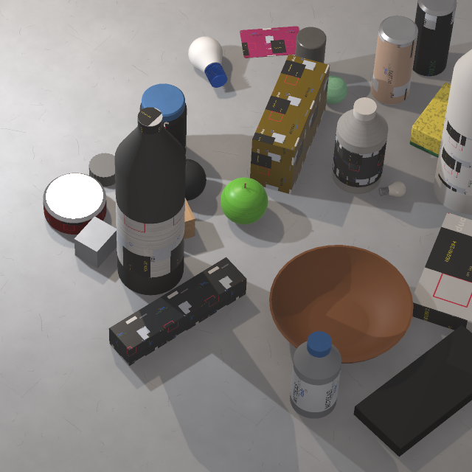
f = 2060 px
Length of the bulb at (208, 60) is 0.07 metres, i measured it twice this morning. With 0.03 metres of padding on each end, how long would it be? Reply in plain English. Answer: Going by the figure you gave, it's 0.13 metres.
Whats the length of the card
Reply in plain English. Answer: Along its longest axis, the card measures 0.08 metres.
